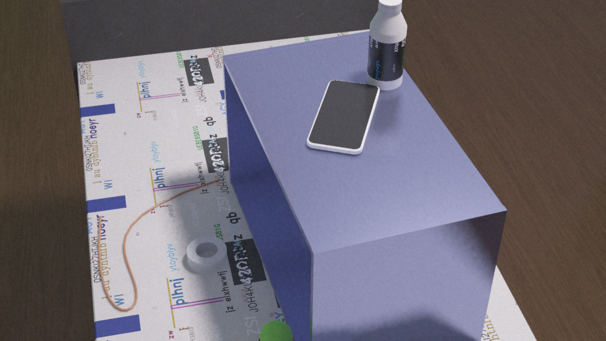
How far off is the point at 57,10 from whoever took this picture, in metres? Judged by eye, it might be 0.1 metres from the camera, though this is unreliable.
Around 3.3 metres
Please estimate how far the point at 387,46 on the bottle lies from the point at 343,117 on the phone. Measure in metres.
Around 0.11 metres
